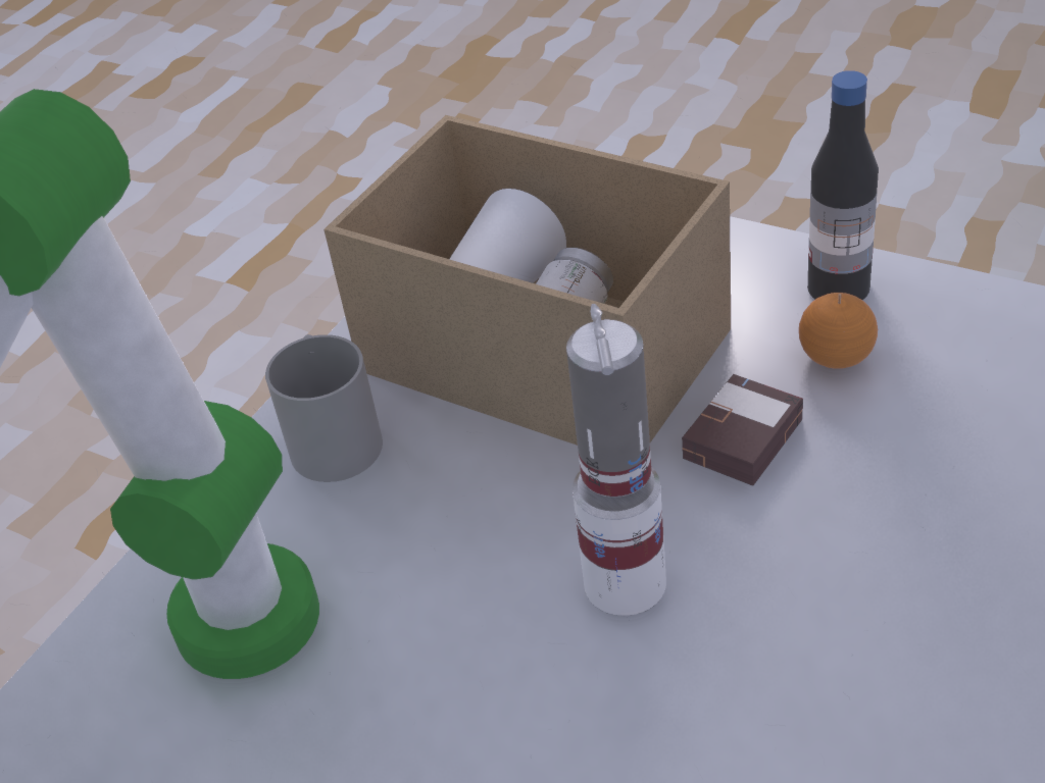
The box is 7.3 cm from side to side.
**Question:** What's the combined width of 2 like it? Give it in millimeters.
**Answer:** 146 millimeters

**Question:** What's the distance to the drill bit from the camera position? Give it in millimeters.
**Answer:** 972 millimeters

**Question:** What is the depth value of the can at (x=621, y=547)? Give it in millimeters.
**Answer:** 1069 millimeters

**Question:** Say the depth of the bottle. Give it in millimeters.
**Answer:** 1288 millimeters

